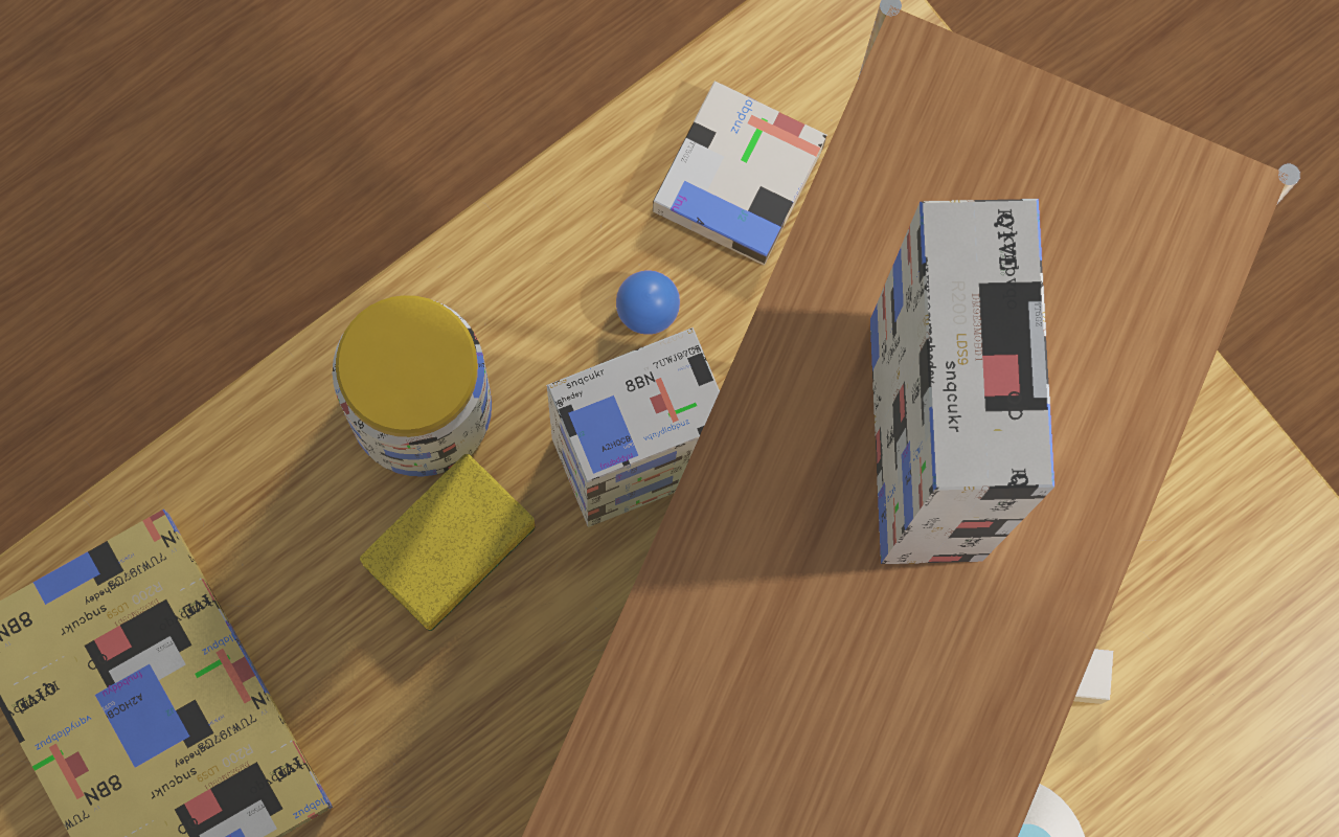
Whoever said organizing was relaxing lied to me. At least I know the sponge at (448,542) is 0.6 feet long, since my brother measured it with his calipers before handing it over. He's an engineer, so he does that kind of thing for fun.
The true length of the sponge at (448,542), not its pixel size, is 0.6 feet.
